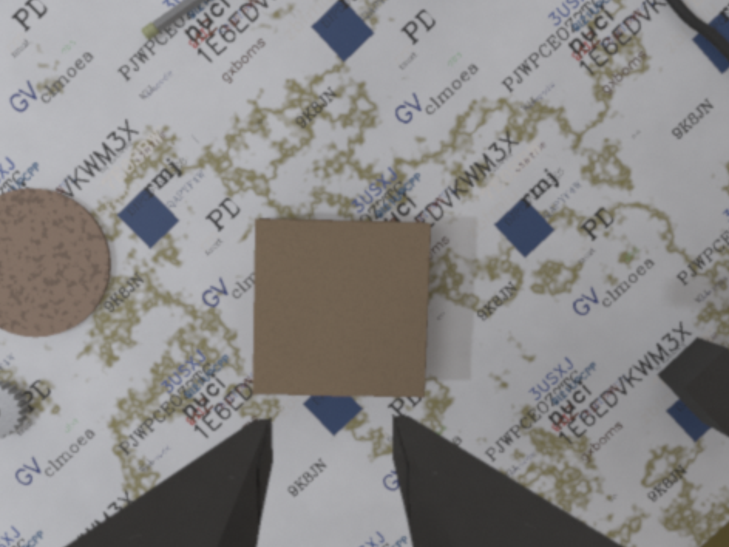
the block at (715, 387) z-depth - 34.1 cm
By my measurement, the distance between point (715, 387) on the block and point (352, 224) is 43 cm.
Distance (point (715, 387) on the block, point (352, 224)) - 43 cm
